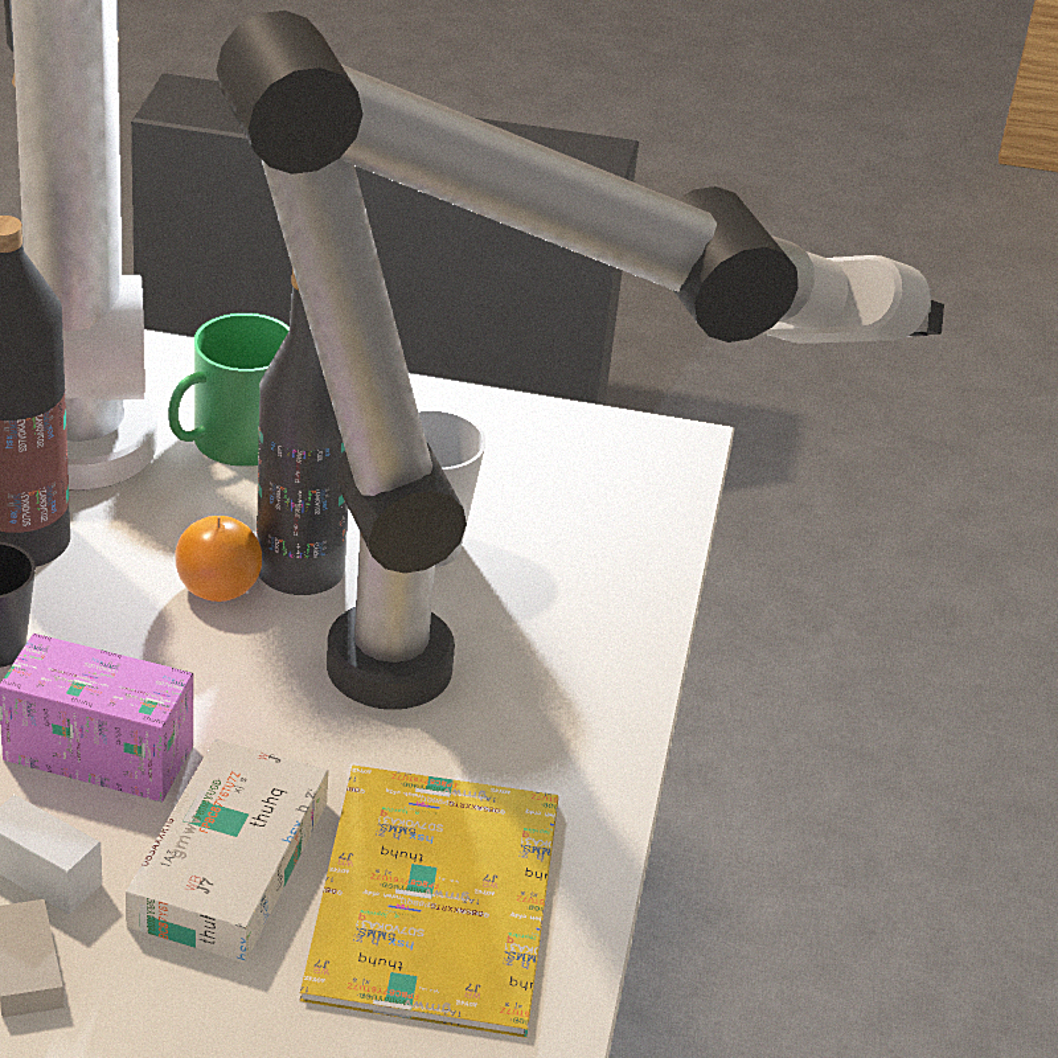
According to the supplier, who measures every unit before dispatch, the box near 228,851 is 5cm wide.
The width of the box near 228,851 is 5cm.
